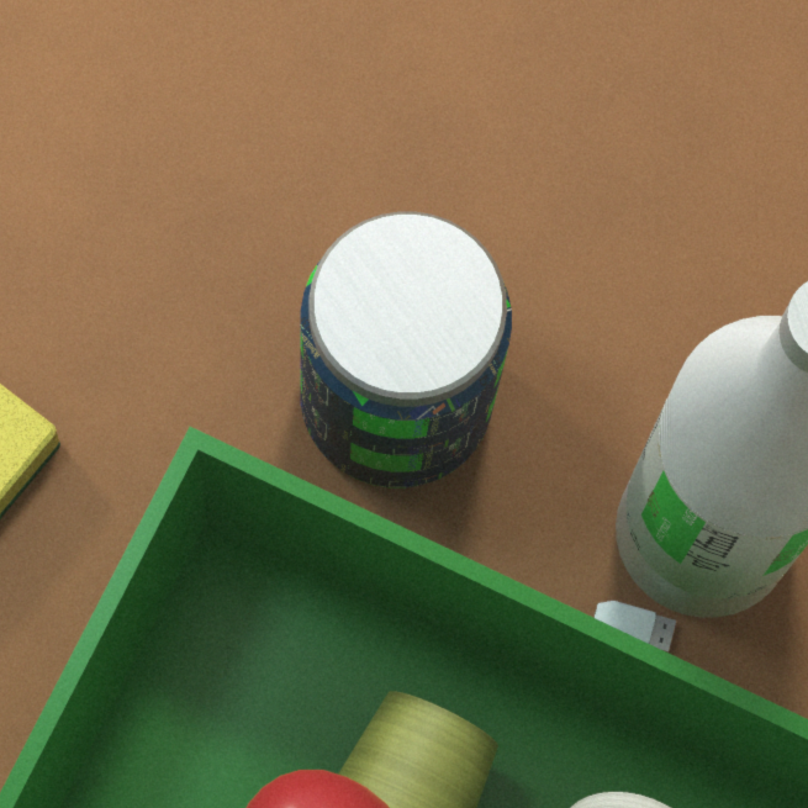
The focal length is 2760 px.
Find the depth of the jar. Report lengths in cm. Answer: 108.1 cm
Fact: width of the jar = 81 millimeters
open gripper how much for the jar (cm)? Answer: 8.1 cm
